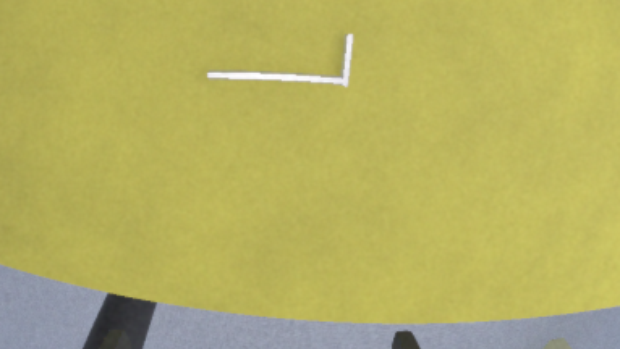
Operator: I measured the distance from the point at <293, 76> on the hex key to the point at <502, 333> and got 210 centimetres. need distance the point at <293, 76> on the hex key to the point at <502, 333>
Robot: 210 centimetres
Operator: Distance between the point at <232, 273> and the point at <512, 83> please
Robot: 21.2 centimetres
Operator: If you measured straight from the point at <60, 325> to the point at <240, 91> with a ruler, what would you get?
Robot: 180.7 centimetres
